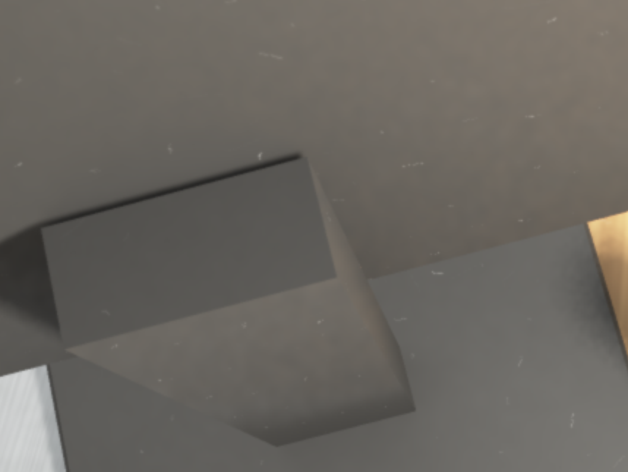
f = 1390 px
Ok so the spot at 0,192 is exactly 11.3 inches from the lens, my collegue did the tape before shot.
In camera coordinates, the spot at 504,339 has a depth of 23.4 inches.
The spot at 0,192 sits 11.3 inches from the camera.
